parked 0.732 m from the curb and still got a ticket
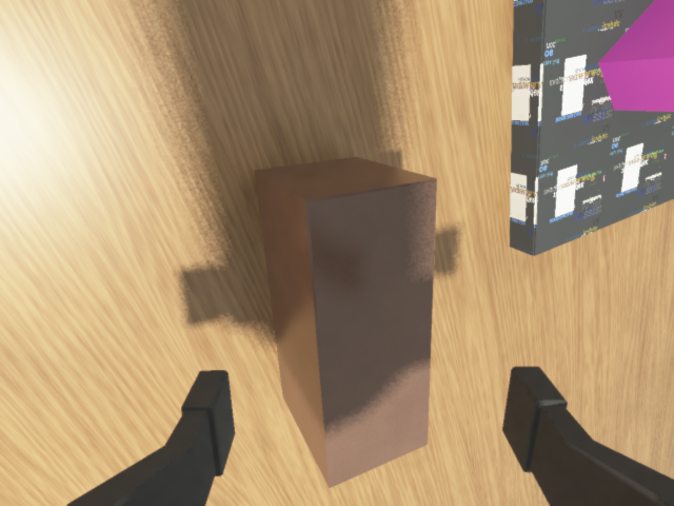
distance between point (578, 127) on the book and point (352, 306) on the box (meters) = 0.196
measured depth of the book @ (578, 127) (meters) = 0.258
